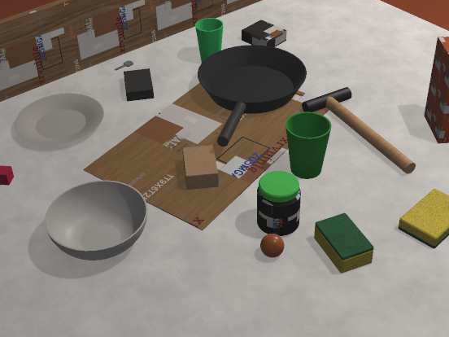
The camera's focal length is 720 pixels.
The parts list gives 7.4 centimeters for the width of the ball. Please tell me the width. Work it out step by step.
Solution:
Physical size = 7.4 cm (as stated)
Answer: 7.4 cm
